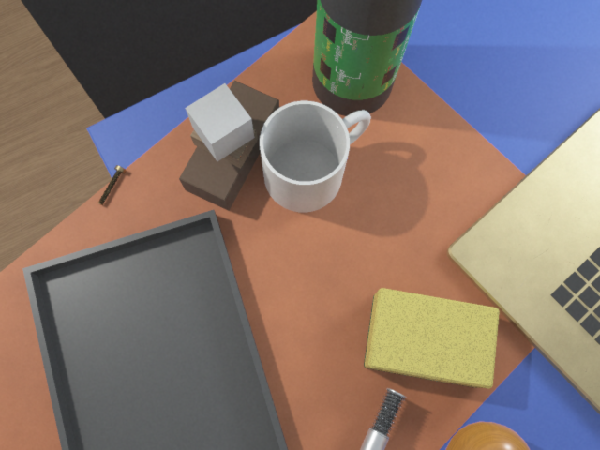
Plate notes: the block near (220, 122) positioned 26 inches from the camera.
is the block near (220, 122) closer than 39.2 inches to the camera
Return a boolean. true
